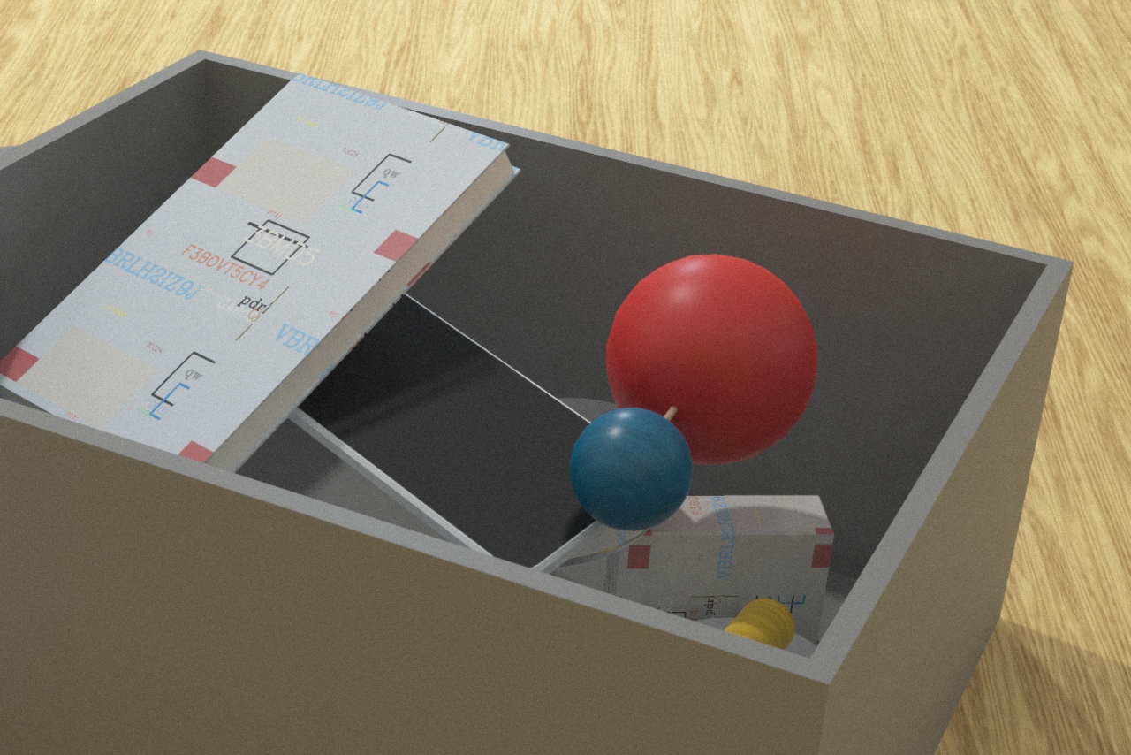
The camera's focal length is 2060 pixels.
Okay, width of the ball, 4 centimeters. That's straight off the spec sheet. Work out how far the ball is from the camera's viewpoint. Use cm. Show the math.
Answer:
Physical size ≈ 4.0 cm (as stated)
Edge pixels: (570, 469), (692, 469)
Size in the image = 692 - 570 = 122 px
Depth = focal length · physical size / size in the image = 2060 · 4.0 / 122 = 67.5 cm
